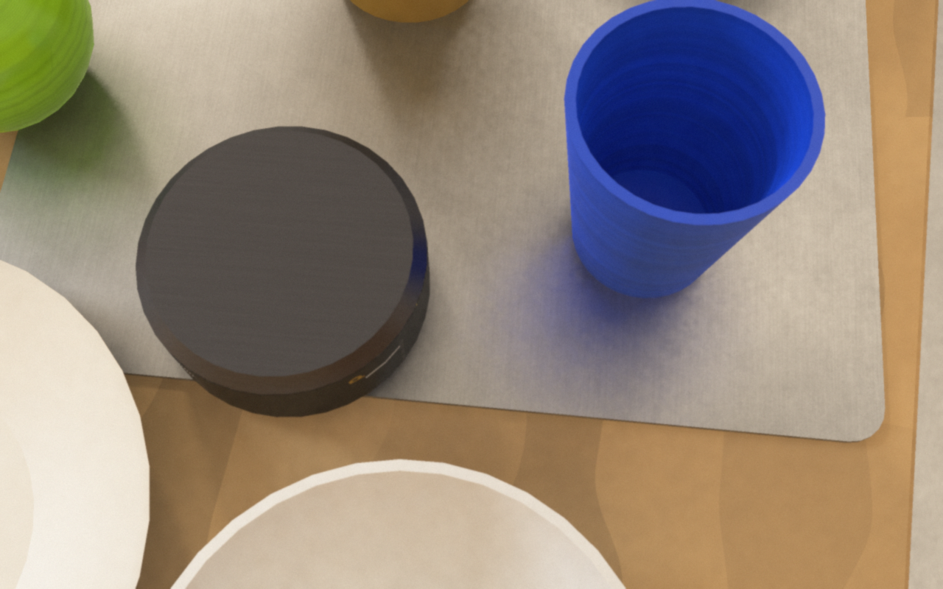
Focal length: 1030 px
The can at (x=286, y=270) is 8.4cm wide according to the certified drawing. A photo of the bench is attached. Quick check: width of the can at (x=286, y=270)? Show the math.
Real size ~ 8.4 cm, as given
No estimate is needed, so the answer is 8.4 cm.
